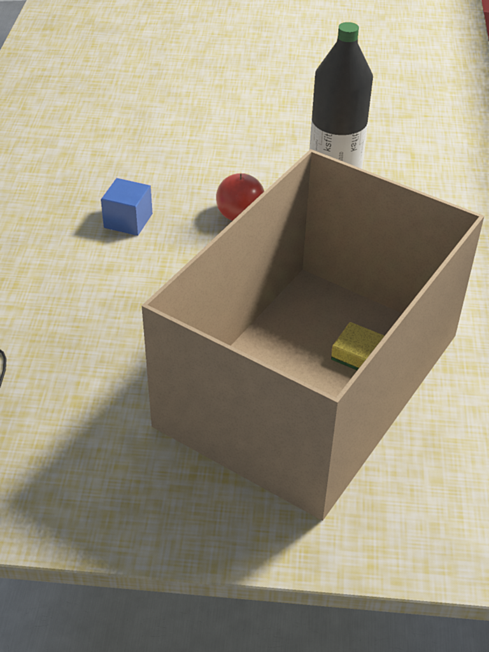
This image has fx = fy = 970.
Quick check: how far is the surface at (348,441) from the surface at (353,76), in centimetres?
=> about 58.5 cm
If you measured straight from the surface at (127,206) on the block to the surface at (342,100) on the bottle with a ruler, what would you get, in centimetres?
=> about 36.7 cm
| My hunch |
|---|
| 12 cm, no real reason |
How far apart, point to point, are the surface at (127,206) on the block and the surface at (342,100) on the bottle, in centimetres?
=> about 36.7 cm
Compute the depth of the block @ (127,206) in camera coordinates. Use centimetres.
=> about 151.1 cm
